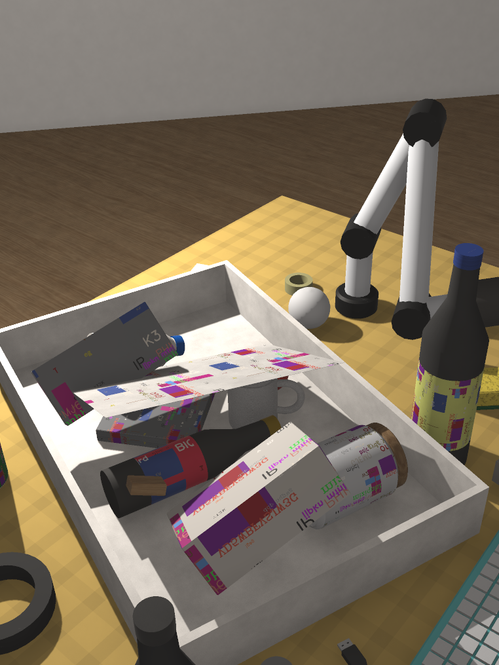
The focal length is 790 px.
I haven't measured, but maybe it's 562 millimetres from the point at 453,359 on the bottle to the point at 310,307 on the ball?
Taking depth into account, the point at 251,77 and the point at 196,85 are 291 millimetres apart.
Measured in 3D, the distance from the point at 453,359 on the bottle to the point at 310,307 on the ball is 363 millimetres.
